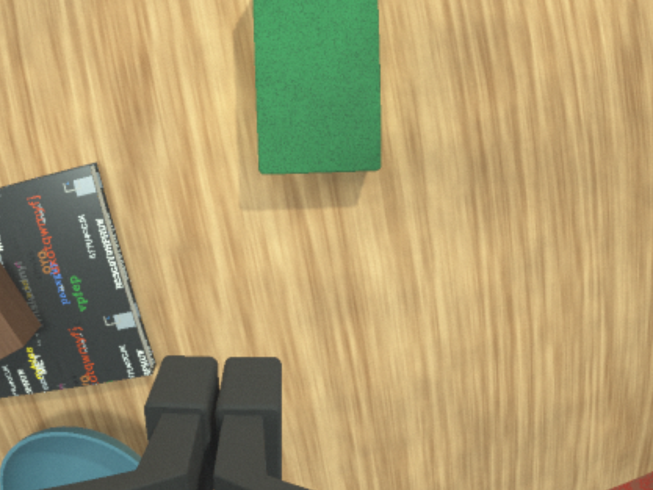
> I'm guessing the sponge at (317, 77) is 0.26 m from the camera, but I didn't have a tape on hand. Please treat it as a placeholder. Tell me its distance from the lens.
about 0.32 m
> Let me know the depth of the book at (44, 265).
about 0.348 m
